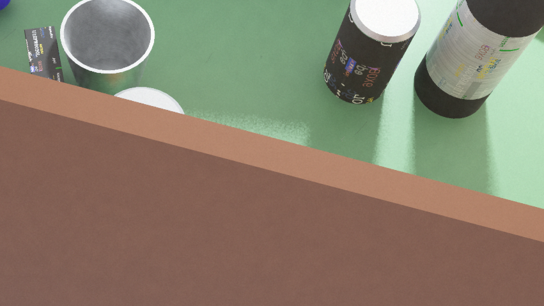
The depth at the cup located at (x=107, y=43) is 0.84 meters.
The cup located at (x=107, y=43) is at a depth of 0.84 meters.
